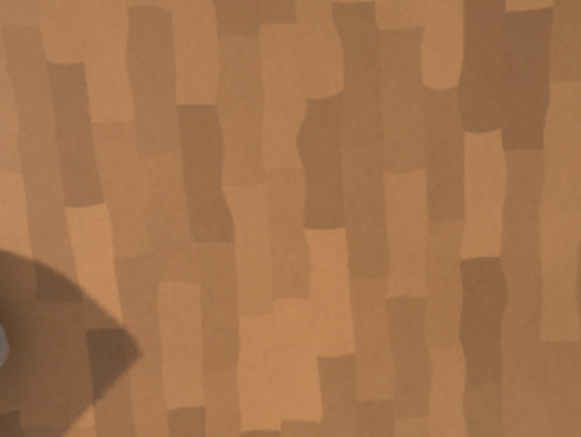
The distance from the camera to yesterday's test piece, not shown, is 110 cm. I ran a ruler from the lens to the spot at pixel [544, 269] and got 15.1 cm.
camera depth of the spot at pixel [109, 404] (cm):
16.4
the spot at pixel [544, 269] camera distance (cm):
15.1
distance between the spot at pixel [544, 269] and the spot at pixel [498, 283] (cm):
1.1
